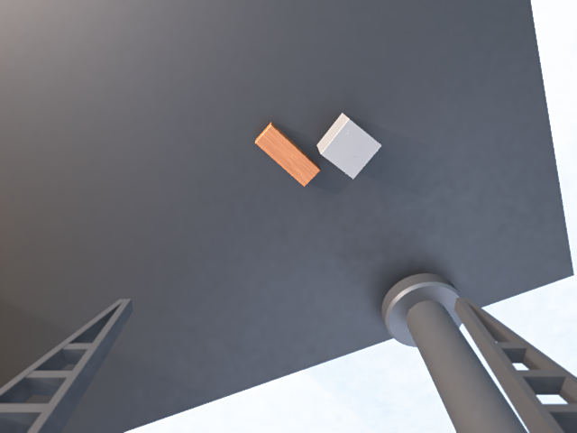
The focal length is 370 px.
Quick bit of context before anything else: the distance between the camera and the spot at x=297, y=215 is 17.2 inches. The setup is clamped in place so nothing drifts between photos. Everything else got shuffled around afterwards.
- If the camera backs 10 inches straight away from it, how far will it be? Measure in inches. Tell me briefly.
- That comes to 27.2 inches.
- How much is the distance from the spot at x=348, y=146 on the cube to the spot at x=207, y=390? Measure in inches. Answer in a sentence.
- As the crow flies, the spot at x=348, y=146 on the cube to the spot at x=207, y=390 is 16.1 inches.
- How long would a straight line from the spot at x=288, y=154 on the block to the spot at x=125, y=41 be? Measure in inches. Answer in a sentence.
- A string stretched from the spot at x=288, y=154 on the block to the spot at x=125, y=41 would measure 7.6 inches.
